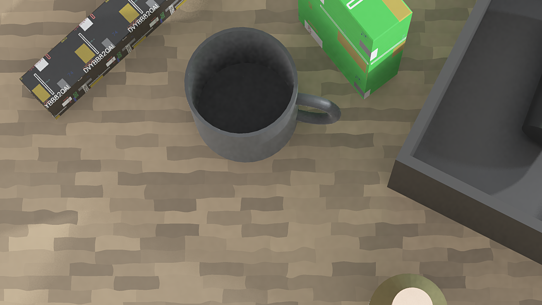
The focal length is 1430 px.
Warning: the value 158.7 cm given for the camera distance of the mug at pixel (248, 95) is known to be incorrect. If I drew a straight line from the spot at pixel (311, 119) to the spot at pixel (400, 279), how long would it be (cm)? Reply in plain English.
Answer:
Roughly 17.7 cm in a straight line.
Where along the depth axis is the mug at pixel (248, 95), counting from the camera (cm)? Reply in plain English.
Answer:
Estimated at 122.9 cm.
